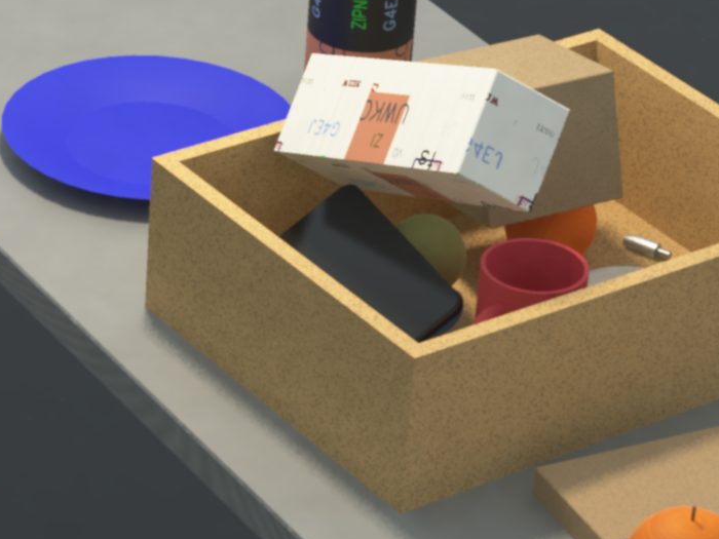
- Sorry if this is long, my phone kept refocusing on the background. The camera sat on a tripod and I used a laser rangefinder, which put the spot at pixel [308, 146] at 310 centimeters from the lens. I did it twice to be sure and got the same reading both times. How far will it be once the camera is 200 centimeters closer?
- 110 centimeters
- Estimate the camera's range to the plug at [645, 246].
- 329 centimeters
